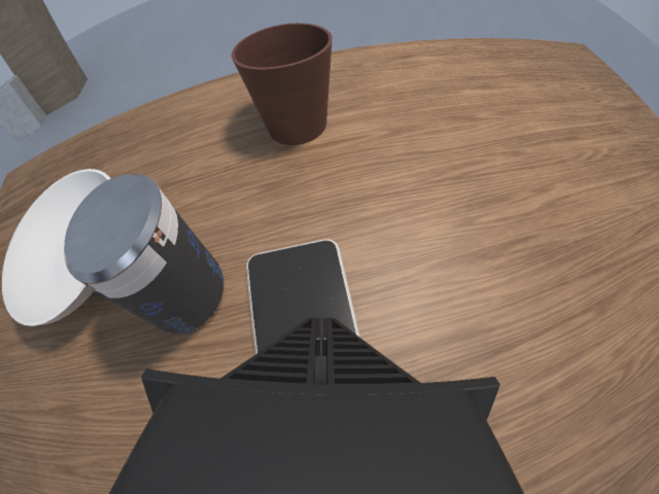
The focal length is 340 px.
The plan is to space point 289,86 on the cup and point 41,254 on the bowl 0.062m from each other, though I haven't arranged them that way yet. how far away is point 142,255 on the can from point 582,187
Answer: 0.383m
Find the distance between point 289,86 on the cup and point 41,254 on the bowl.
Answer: 0.321m
